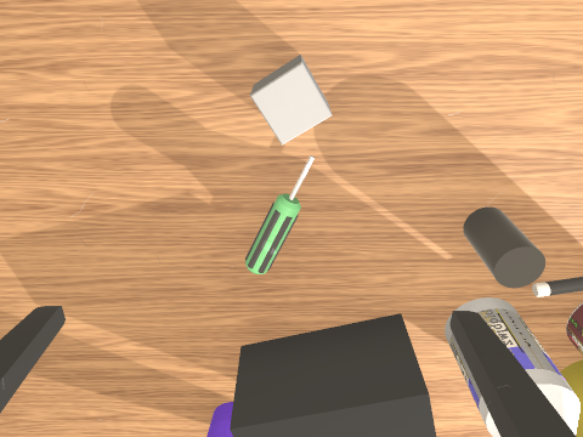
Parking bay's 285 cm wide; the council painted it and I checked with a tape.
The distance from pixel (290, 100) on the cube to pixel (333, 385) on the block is 22 cm.
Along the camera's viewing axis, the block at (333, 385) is 34 cm out.
